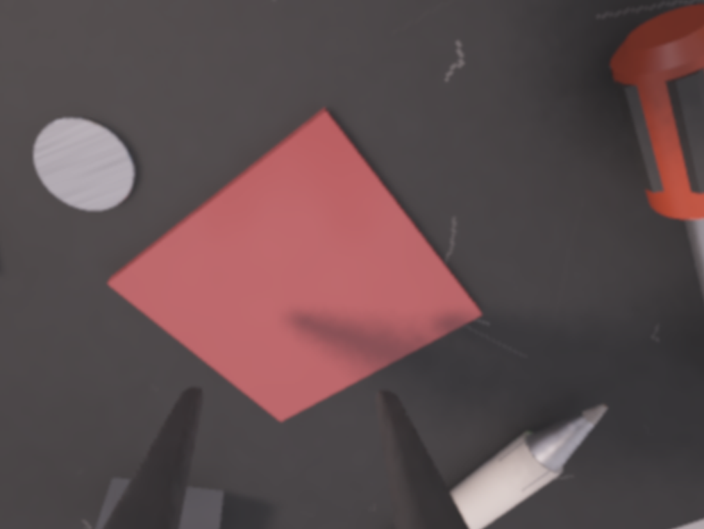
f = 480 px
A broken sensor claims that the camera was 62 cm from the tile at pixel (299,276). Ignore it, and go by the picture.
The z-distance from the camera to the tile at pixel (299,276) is 12 cm.
